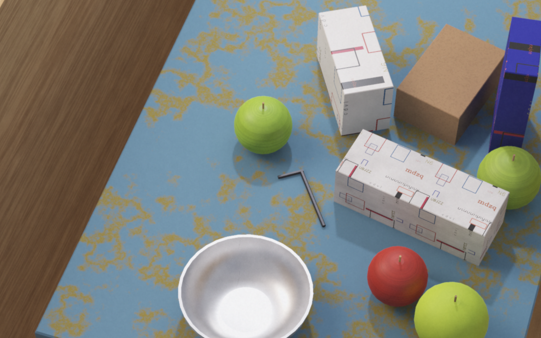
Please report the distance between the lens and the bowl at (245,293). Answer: The depth is 1.72 m.
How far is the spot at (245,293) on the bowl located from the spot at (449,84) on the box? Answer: ~0.37 m
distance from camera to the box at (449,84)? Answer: About 1.84 m from the camera.
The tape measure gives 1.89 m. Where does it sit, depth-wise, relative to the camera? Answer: The camera is 1.89 m from the box at (449,84).
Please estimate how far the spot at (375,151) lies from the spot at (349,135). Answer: Straight line: 0.1 m.
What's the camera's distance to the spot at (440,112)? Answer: Depth: 1.87 m.
